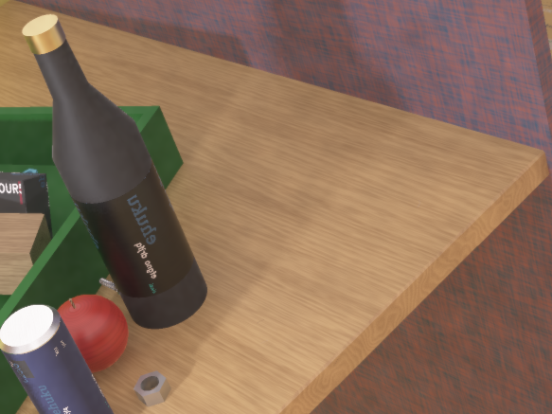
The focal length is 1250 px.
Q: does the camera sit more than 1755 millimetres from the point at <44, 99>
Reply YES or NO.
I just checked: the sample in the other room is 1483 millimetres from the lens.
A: NO
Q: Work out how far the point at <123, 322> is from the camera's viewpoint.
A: Estimated at 1082 millimetres.
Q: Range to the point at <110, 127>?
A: The depth is 1008 millimetres.
